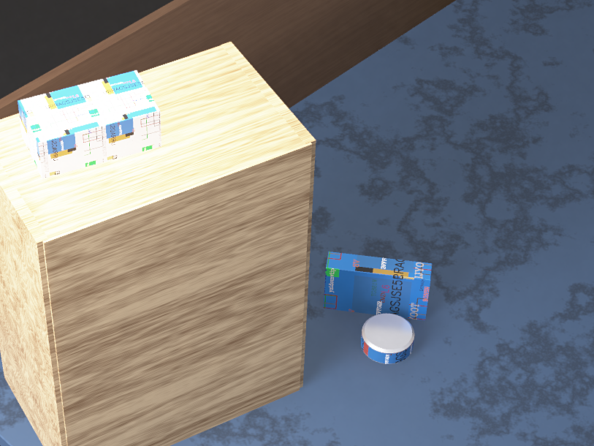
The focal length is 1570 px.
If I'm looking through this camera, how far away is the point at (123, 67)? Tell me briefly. About 2.89 m.
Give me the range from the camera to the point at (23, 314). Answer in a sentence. I'd estimate 2.2 m.
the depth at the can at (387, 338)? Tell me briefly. Close to 2.53 m.
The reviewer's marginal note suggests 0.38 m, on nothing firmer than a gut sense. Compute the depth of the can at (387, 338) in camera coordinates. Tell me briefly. About 2.53 m.
